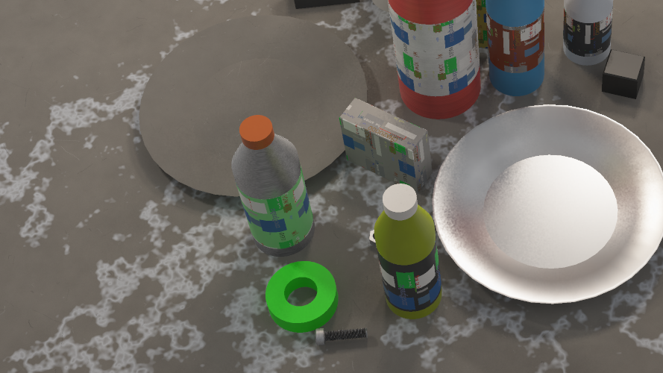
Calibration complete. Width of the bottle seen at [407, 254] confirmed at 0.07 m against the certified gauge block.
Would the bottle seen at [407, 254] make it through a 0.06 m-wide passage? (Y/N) N.
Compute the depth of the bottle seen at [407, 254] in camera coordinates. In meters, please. Around 1.65 m.
